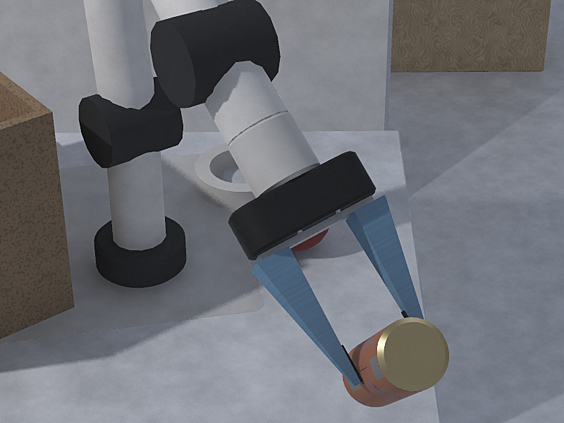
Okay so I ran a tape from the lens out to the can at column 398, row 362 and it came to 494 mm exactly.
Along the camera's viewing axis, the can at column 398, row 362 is 494 mm out.
